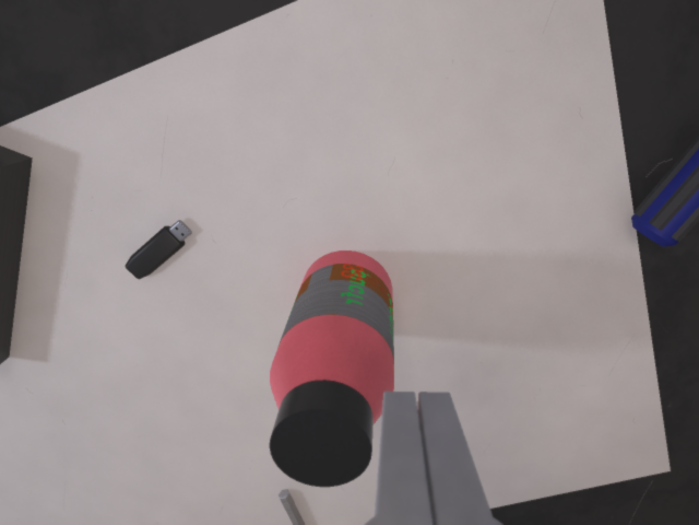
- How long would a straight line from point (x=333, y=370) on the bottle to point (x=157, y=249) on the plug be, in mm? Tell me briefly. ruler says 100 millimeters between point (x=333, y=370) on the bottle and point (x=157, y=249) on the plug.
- Point (x=333, y=370) on the bottle and point (x=157, y=249) on the plug are 100 millimeters apart.
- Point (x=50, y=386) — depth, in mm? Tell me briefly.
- The camera is separated from point (x=50, y=386) by 226 millimeters.
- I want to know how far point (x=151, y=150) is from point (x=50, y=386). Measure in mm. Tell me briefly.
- From point (x=151, y=150) to point (x=50, y=386) it is 129 millimeters.
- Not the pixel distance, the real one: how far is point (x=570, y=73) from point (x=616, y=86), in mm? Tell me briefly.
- The 3D distance between point (x=570, y=73) and point (x=616, y=86) comes to 17 millimeters.
